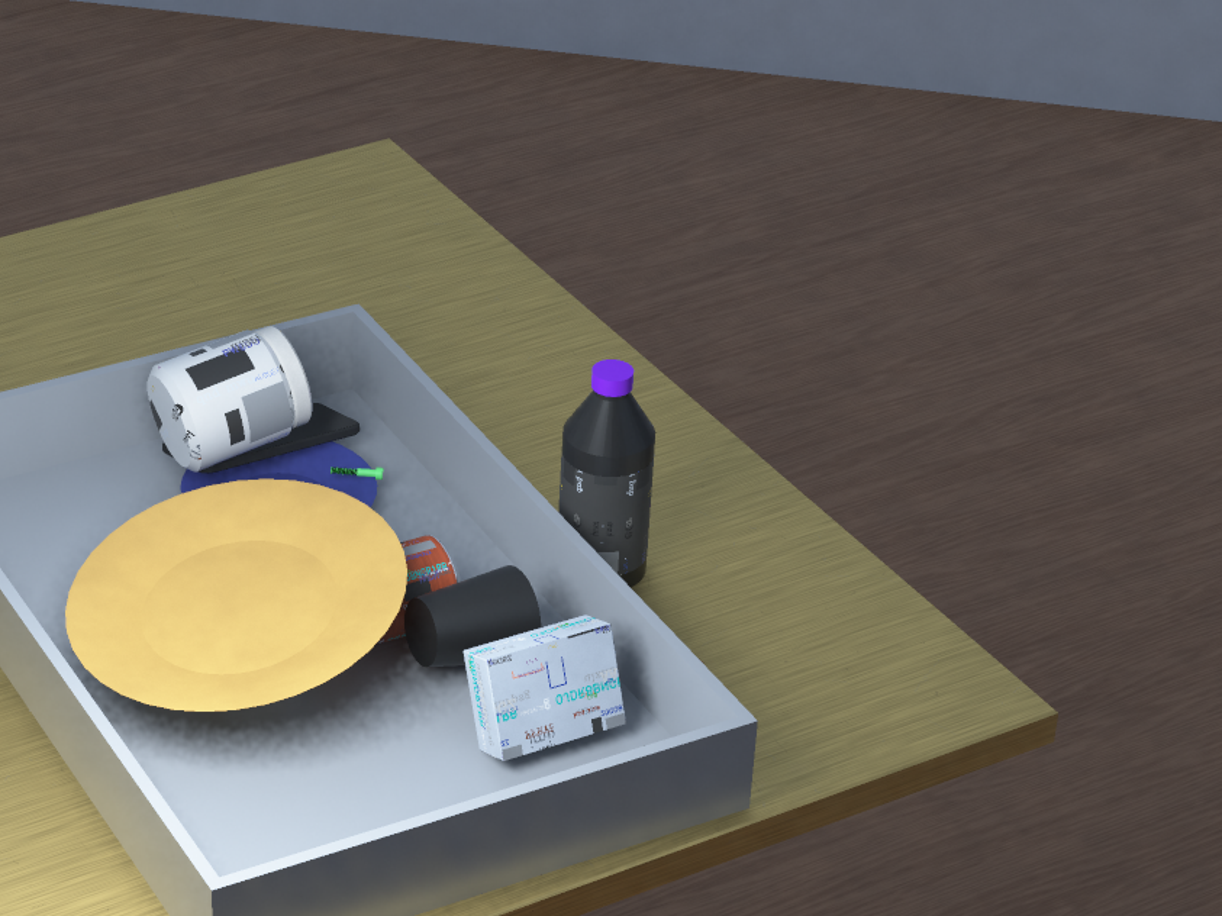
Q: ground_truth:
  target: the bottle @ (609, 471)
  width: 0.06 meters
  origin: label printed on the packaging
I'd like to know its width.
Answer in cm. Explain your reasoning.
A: Physical span = 6.0 cm (given)
There's nothing to calculate: the width is 6.0 cm.
